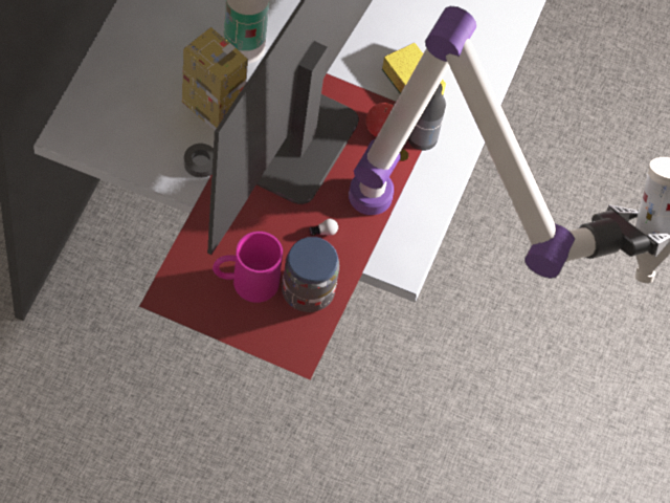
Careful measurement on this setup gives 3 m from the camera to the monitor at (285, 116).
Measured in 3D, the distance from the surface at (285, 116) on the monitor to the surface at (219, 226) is 0.21 m.
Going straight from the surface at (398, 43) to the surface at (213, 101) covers 0.36 m.
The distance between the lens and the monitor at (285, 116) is 3 m.
